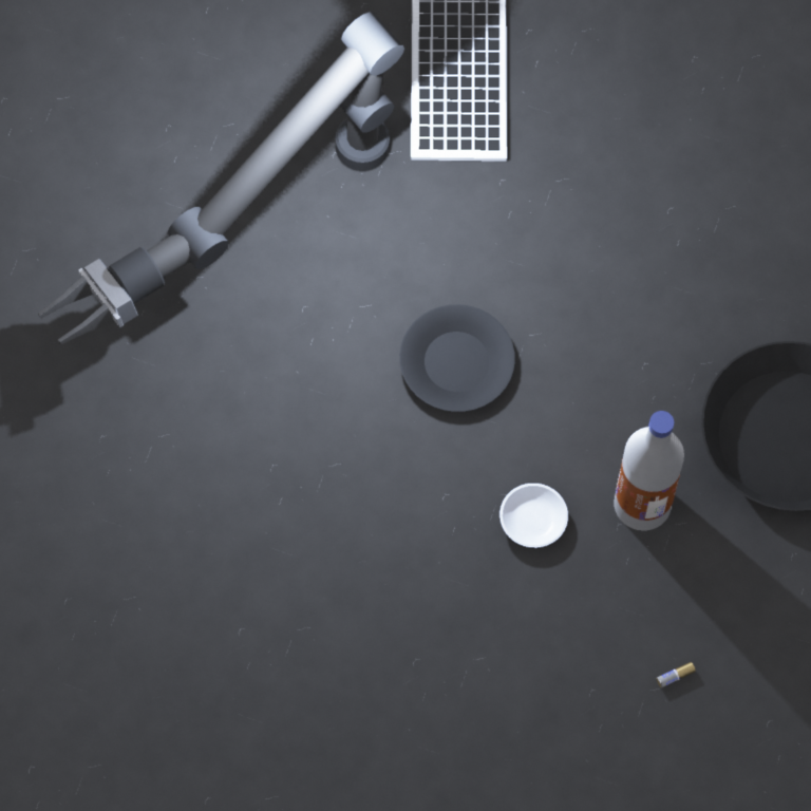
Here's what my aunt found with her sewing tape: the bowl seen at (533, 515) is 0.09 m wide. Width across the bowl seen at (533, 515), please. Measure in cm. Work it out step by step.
Physical span = 9.0 cm (from the question)
No estimate is needed, so the answer is 9.0 cm.
